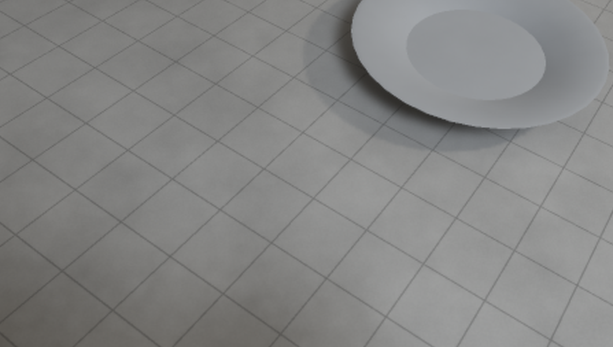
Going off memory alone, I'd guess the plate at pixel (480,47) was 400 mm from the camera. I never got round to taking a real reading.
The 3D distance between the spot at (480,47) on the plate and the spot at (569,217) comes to 125 mm.
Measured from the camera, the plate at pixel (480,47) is 330 mm away.
